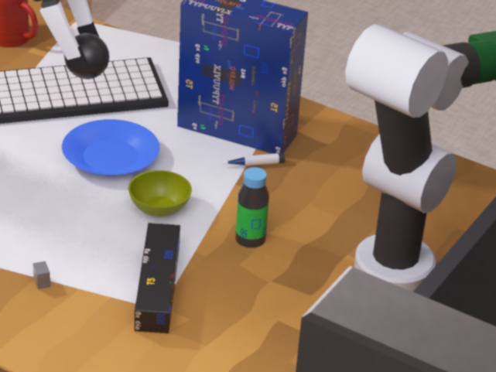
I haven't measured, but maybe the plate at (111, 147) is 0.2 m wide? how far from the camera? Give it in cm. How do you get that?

Physical size ≈ 14.3 cm
Opposite edges: (62, 146), (159, 146)
Size in the image = 159 - 62 = 97 px
Focal length ≈ 1500 px
Distance from the camera = focal length × physical size / size in the image = 1500 × 14.3 / 97 = 221.1 cm
